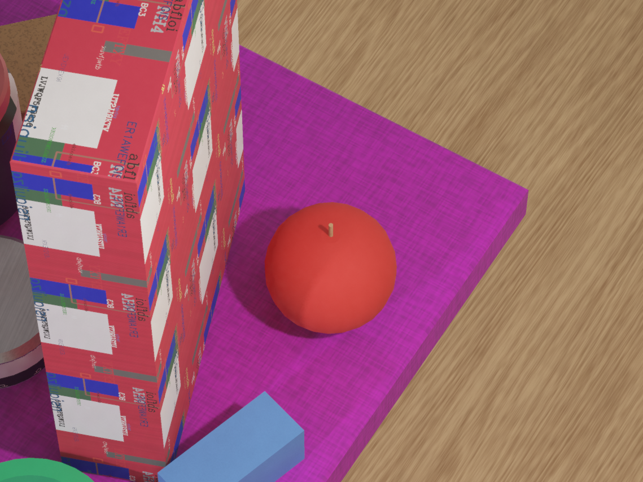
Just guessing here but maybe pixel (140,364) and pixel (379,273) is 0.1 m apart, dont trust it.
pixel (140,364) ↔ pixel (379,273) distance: 0.18 m
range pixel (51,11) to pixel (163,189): 0.38 m
